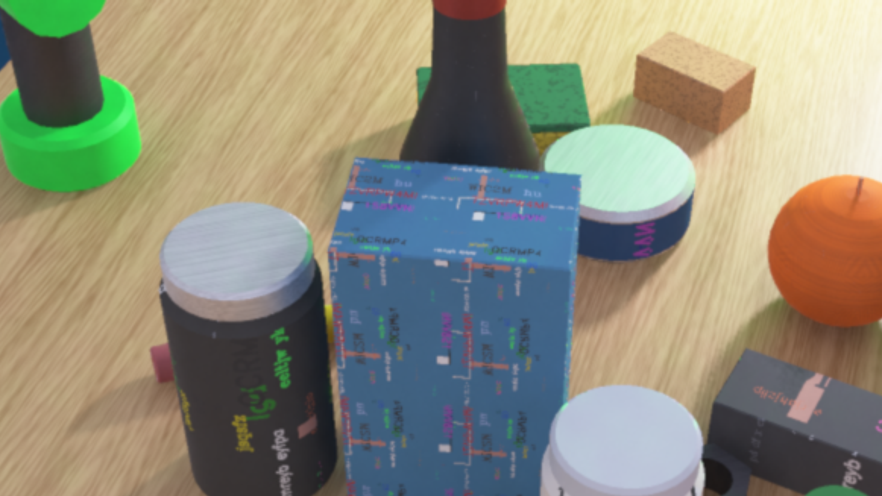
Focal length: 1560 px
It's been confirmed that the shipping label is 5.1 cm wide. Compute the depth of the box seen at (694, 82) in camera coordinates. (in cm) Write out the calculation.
True size ≈ 4.4 cm
Edges: (678, 116), (707, 48)
Size in pixels = sqrt((707 - 678)^2 + (116 - 48)^2) = 74 px
Distance from the camera = focal length * true size / size in pixels = 1560 * 4.4 / 74 = 92.8 cm
